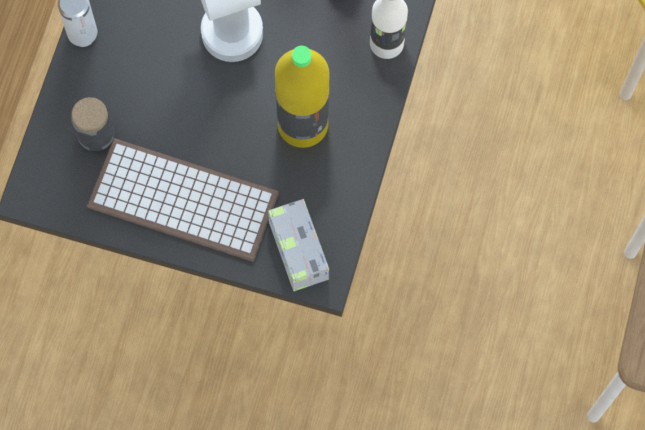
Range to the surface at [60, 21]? It's roughly 4.2 m from the lens.
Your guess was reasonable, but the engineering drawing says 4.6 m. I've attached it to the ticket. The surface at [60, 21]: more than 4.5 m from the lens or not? Yes
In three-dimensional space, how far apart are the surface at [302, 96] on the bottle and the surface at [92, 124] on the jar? 0.4 m
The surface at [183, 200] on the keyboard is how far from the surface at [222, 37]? Straight line: 0.3 m.
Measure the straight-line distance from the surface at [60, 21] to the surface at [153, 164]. Straight line: 1.3 m.
